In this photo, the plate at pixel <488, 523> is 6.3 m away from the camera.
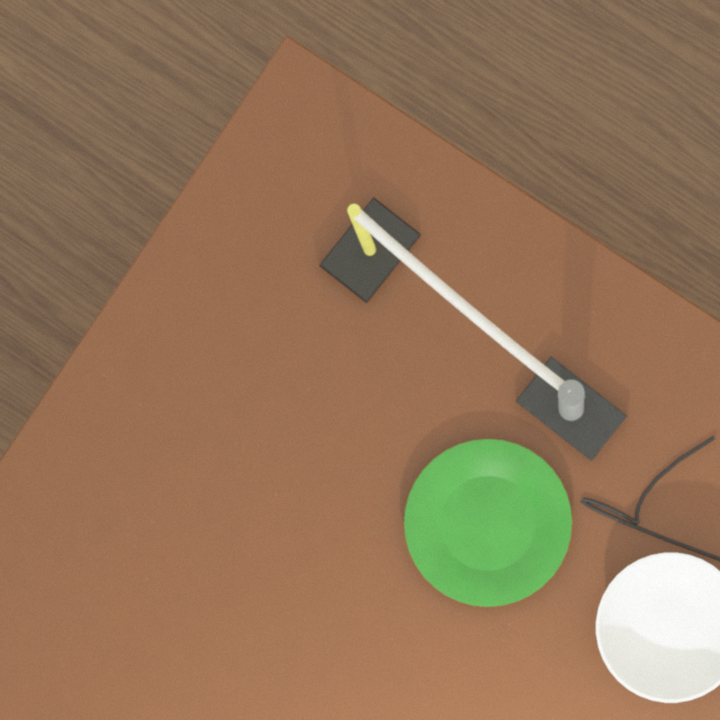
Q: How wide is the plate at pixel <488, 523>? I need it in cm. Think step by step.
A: Depth = 630.0 cm (your figure)
Opposite edges: (429, 464), (547, 582)
Apparent span = √((547 − 429)² + (582 − 464)²) = 167 px
Focal length ≈ 4780 px
Actual span = depth × apparent span ÷ focal length = 630.0 × 167 ÷ 4780 = 22.0 cm
